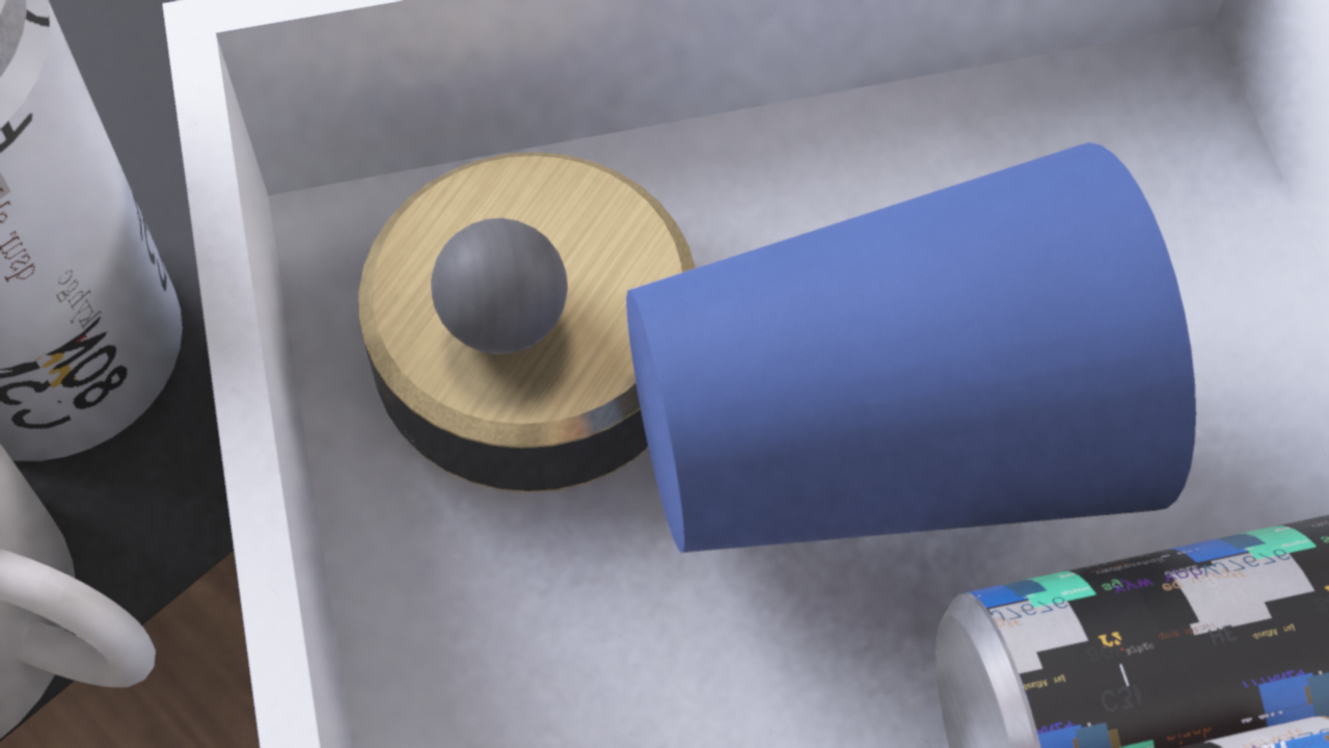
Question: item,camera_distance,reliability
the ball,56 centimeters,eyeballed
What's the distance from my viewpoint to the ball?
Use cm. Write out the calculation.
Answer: Actual size: about 3.2 cm
Edge pixels: (431, 286), (567, 286)
Size in pixels = 567 - 431 = 136 px
Focal length: about 1890 px
Depth = focal length * actual size / size in pixels = 1890 * 3.2 / 136 = 44.5 cm
